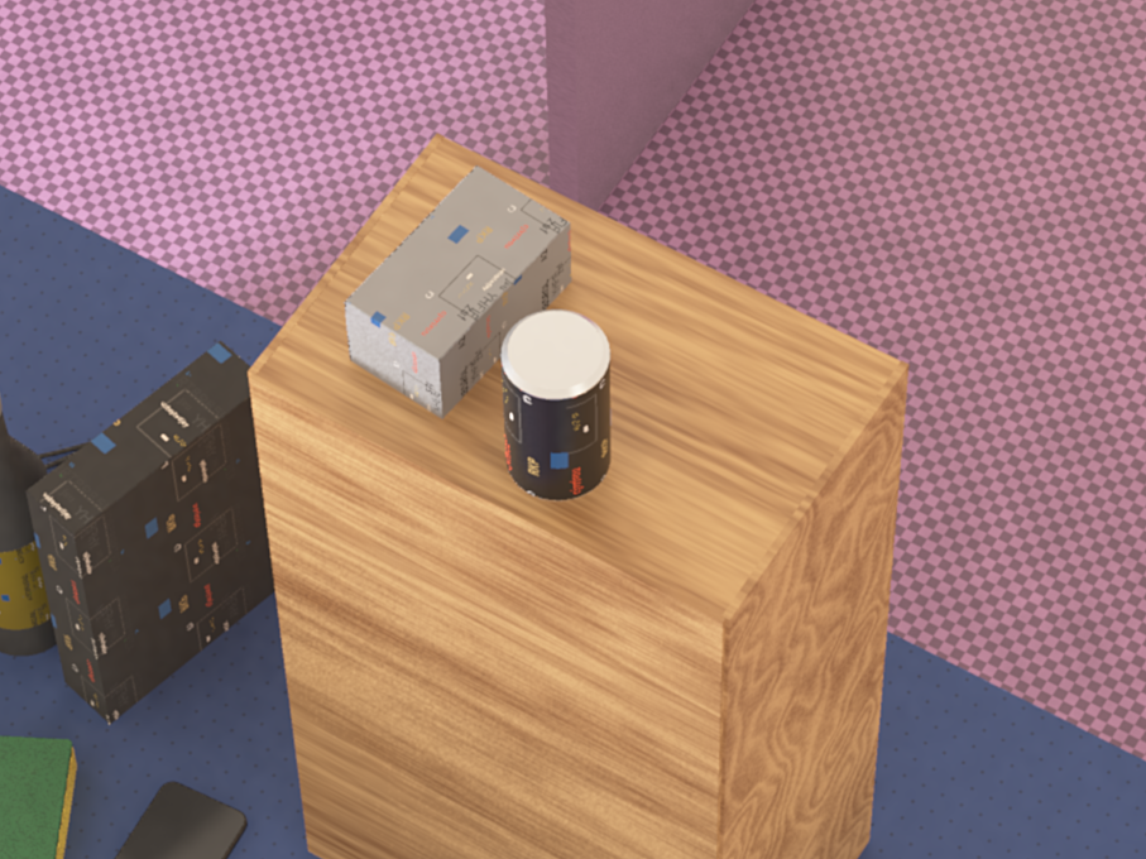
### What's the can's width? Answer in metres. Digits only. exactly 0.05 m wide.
0.05

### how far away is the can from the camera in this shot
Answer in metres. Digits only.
2.17

